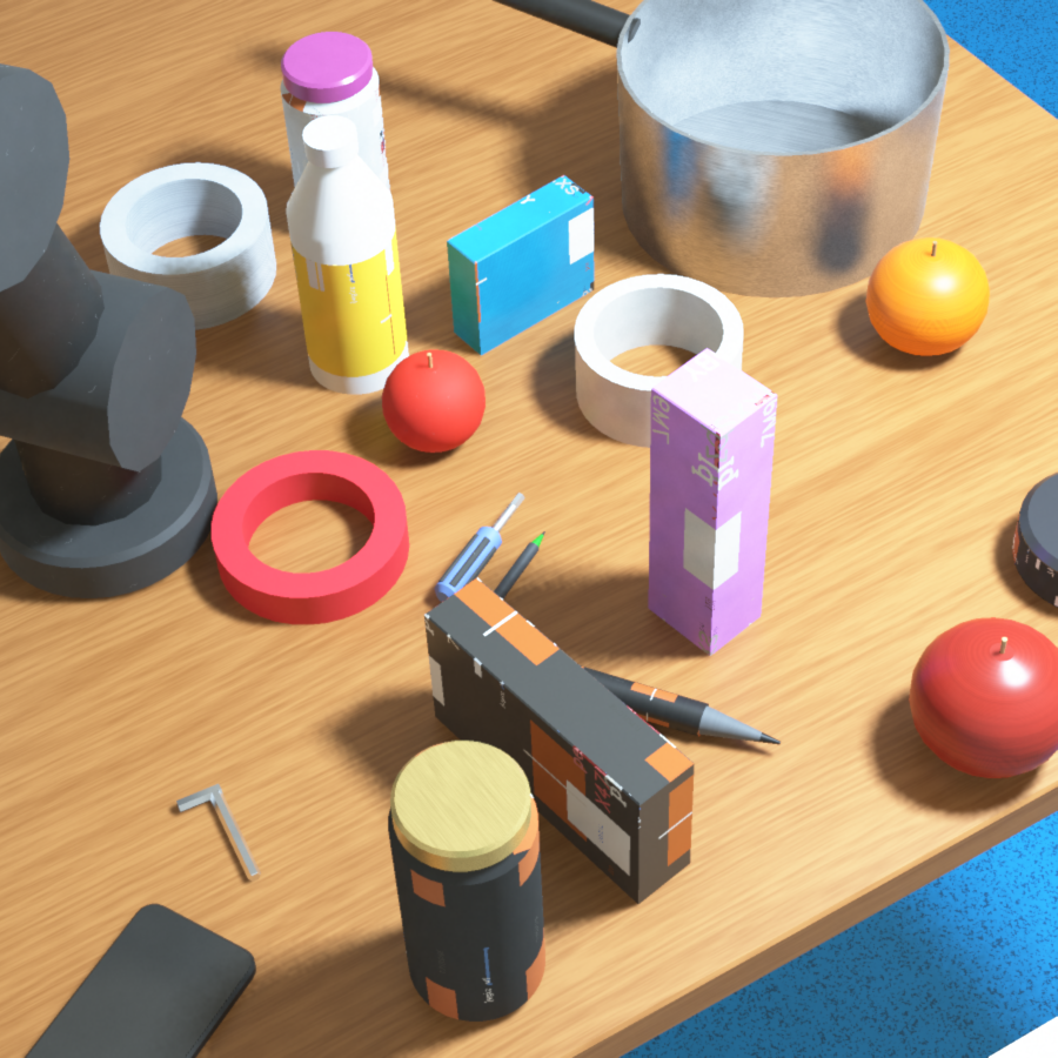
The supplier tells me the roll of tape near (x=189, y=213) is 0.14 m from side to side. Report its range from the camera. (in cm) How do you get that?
Actual size ≈ 14.0 cm, as given
Opposite edges: (107, 260), (271, 233)
Size in the image = √((271 − 107)² + (260 − 233)²) = 166 px
Focal length ≈ 2170 px
Depth = focal length × actual size ÷ size in the image = 2170 × 14.0 ÷ 166 = 183.0 cm
